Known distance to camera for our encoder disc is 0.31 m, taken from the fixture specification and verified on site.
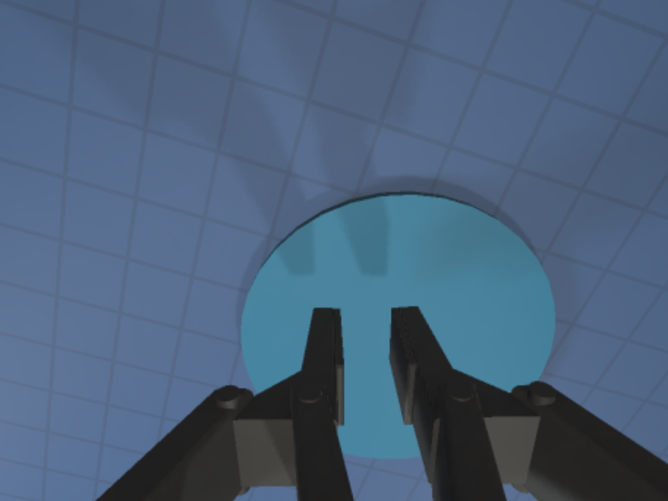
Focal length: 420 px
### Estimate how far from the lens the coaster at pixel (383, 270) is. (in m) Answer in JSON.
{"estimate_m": 0.127}

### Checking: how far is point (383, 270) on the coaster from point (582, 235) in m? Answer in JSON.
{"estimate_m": 0.06}

